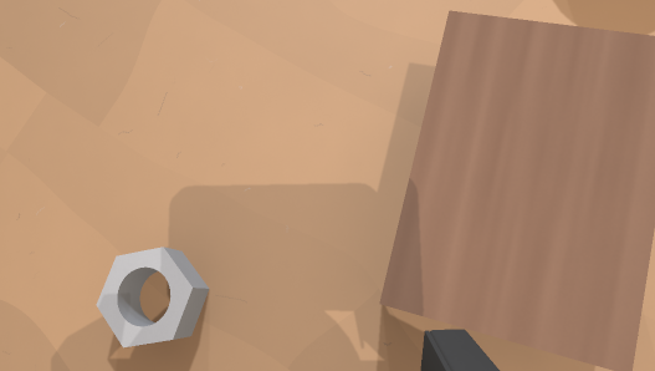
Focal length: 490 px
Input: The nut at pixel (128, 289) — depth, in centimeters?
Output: 21.1 centimetres
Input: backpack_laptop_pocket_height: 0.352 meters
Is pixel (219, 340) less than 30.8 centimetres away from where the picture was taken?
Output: yep
